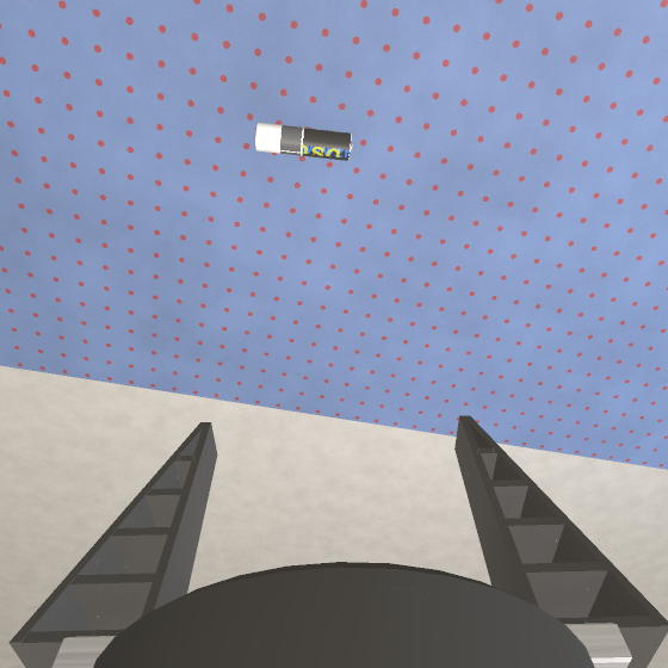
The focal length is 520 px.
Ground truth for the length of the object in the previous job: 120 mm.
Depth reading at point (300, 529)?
1794 mm
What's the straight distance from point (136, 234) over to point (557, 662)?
309 mm
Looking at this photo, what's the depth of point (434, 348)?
366 mm
